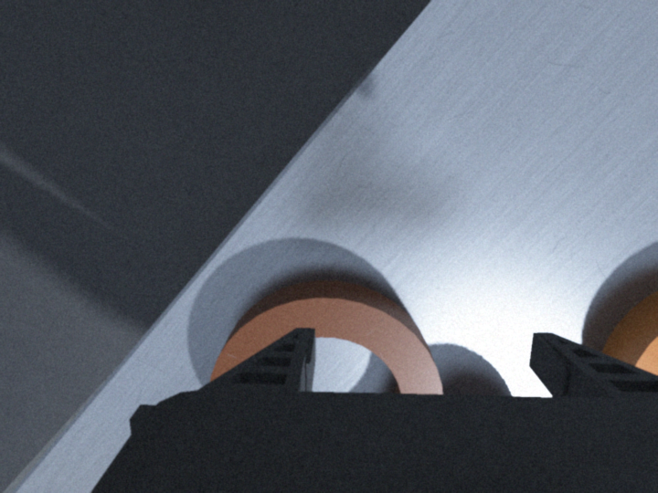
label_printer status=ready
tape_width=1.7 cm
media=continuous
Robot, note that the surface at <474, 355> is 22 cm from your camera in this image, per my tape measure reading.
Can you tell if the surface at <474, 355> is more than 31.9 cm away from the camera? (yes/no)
no

